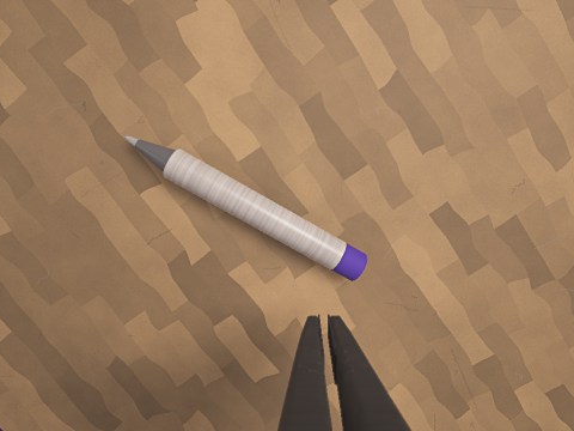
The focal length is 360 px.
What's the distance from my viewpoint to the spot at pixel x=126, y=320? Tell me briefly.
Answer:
The spot at pixel x=126, y=320 is at a depth of 0.22 meters.
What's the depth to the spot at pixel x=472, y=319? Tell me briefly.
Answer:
Seen from the camera, the spot at pixel x=472, y=319 lies at a depth of 0.219 meters.
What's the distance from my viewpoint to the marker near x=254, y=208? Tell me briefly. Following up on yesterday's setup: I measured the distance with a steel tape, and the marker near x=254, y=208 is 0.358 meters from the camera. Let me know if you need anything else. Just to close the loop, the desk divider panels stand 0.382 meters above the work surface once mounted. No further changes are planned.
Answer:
Seen from the camera, the marker near x=254, y=208 lies at a depth of 0.358 meters.
